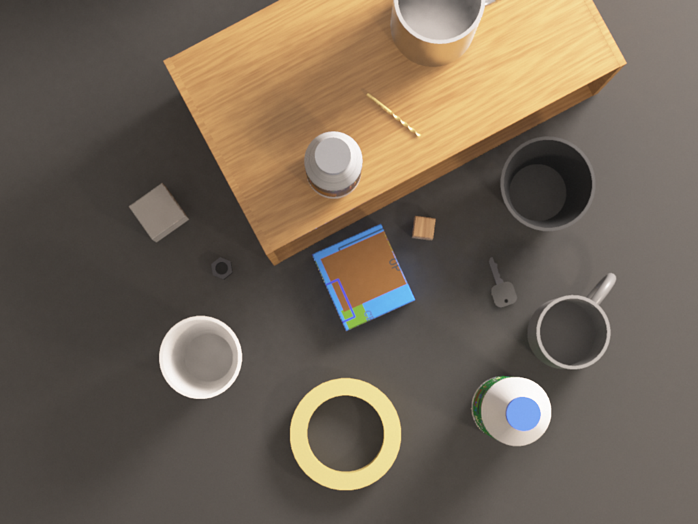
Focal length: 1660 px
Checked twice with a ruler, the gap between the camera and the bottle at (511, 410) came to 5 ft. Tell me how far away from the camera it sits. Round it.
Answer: 5 ft
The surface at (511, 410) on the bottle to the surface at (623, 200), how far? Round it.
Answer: roughly 1 ft
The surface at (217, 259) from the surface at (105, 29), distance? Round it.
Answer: roughly 1 ft
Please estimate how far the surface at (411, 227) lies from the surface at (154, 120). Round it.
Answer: roughly 1 ft
